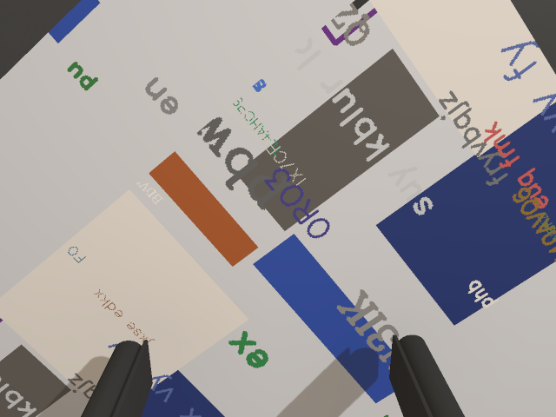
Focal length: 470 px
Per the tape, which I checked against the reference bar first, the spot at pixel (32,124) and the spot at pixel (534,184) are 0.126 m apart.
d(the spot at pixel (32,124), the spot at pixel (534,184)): 0.126 m
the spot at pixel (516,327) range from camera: 0.13 m
